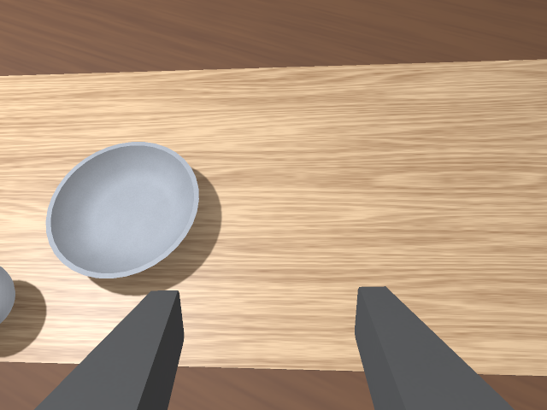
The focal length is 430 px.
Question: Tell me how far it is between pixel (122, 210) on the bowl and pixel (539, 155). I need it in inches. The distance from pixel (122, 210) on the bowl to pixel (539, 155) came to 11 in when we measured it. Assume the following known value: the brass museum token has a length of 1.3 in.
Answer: 11 in

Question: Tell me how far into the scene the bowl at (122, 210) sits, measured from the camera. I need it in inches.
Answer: 11.1 in

